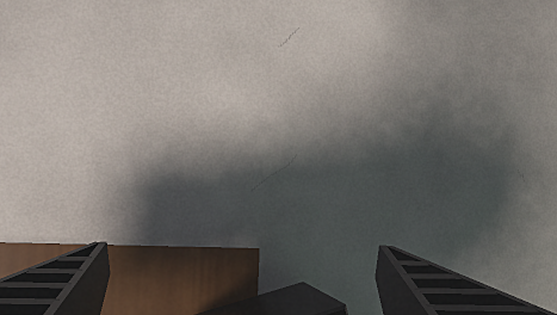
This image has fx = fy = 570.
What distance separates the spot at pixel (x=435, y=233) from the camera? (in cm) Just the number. 18.6
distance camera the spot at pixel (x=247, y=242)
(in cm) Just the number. 16.9
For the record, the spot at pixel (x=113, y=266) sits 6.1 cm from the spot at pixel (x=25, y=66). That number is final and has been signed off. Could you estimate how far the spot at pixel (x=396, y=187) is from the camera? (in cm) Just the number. 18.3
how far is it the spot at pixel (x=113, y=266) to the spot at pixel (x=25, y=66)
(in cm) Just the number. 6.1
